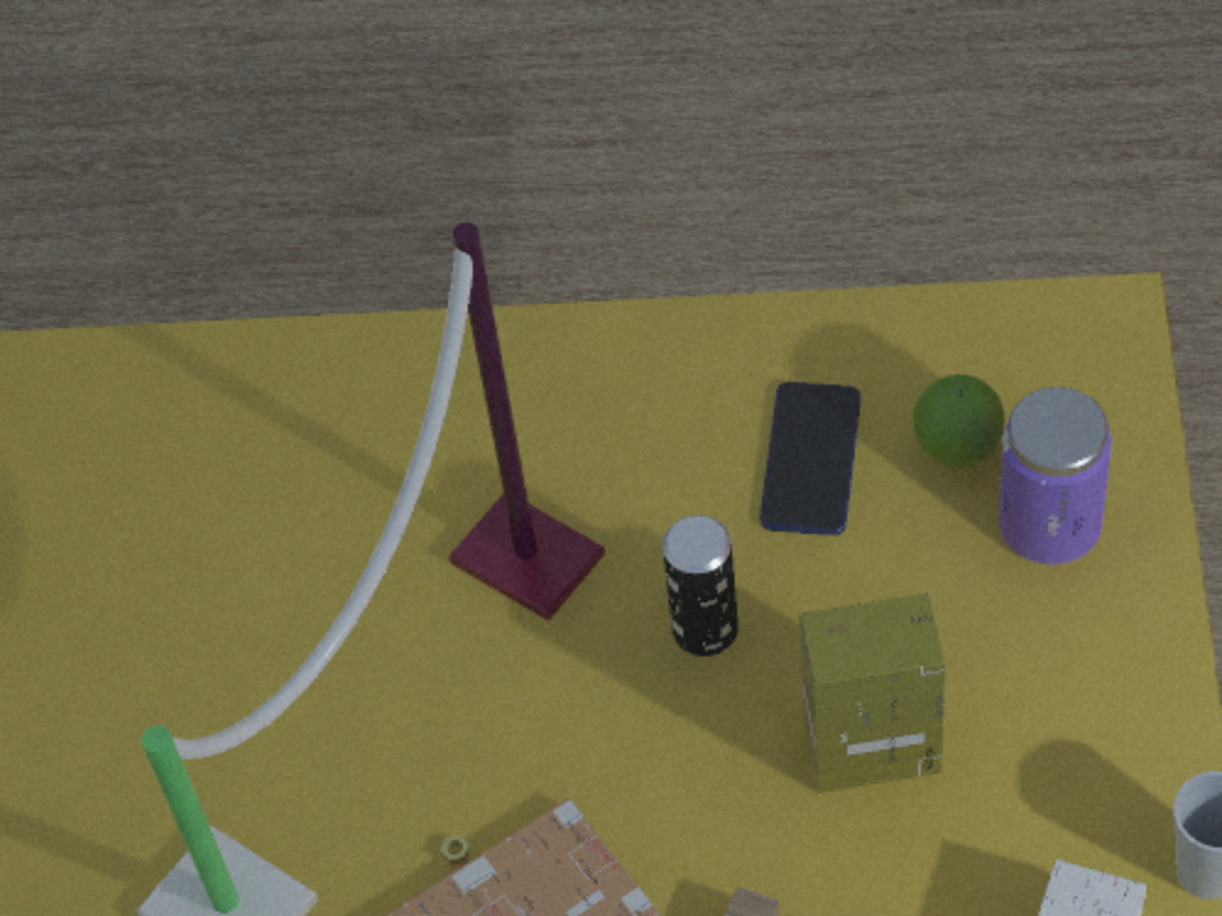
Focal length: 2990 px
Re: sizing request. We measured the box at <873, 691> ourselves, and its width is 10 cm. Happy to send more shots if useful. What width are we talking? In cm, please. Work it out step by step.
Actual size ~ 10.0 cm (from the question)
There's nothing to calculate: the width is 10.0 cm.
